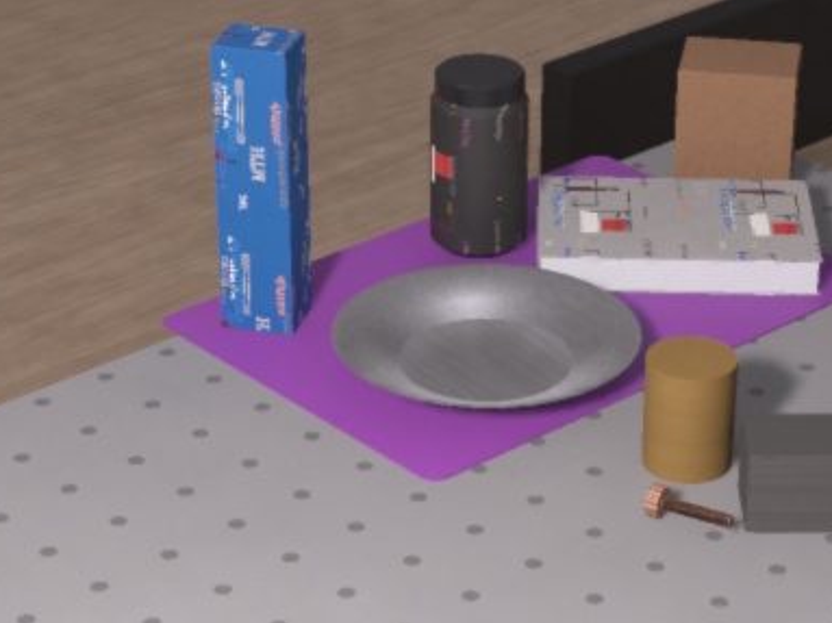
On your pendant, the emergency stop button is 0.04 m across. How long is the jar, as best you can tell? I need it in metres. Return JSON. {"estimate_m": 0.13}
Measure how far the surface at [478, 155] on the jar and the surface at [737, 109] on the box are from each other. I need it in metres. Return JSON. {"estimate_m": 0.2}
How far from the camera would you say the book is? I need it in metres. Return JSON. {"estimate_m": 1.72}
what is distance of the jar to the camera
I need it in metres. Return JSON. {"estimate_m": 1.7}
